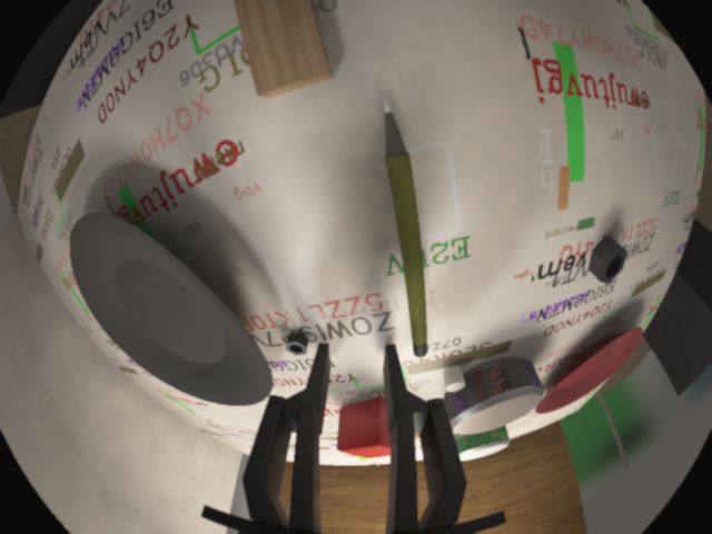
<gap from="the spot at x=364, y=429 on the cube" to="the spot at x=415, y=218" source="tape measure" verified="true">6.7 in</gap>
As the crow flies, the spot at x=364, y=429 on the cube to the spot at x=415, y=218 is 6.7 in.
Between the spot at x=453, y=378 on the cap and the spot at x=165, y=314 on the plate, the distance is 8.4 in.
